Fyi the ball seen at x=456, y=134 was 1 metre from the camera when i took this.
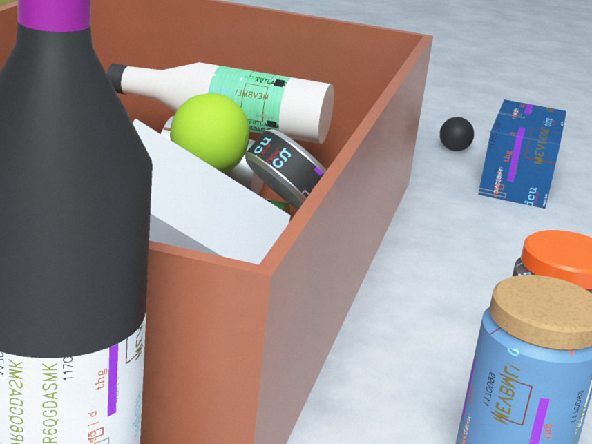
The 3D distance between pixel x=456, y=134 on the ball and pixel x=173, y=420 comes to 0.61 metres.
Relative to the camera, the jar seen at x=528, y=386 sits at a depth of 0.46 metres.
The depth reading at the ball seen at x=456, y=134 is 1 metre.
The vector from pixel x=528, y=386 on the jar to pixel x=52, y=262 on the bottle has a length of 0.24 metres.
